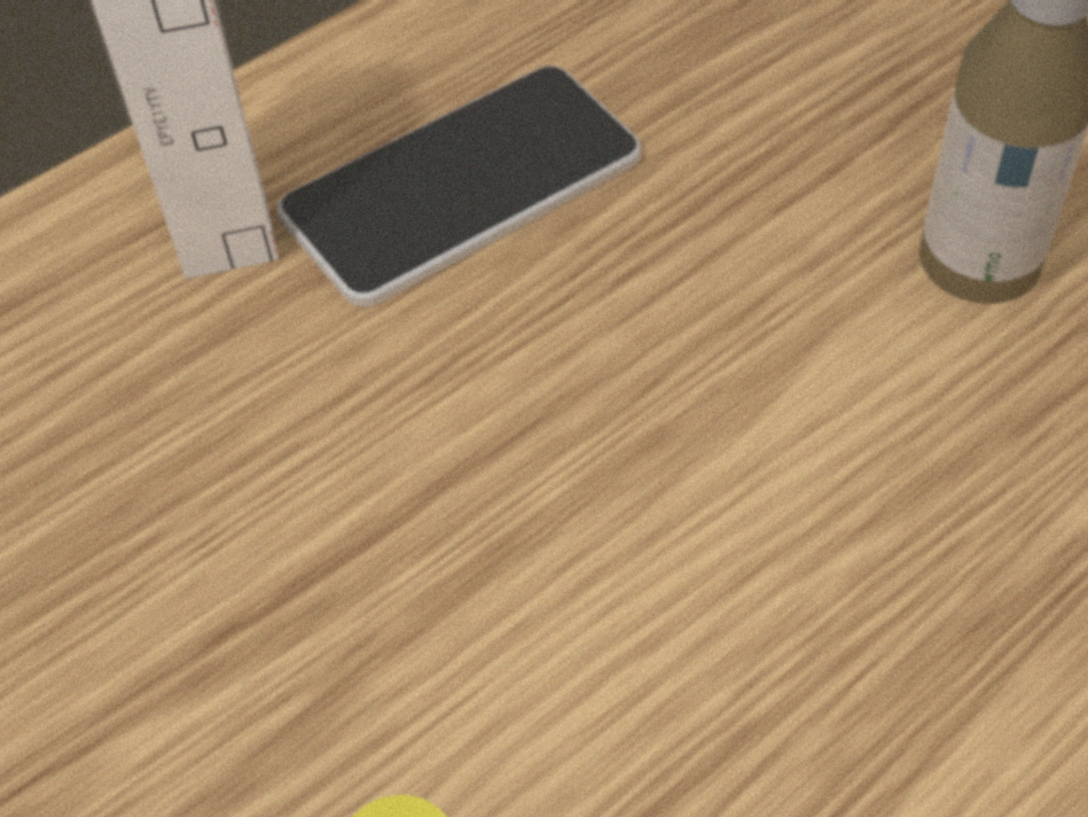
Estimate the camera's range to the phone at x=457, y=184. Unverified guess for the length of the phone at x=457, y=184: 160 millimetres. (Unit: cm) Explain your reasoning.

Physical size ~ 15.4 cm
Opposite edges: (312, 258), (608, 110)
Size in pixels = sqrt((608 - 312)**2 + (258 - 110)**2) = 331 px
Focal length ~ 1600 px
Depth = focal length * physical size / size in pixels = 1600 * 15.4 / 331 = 74.4 cm
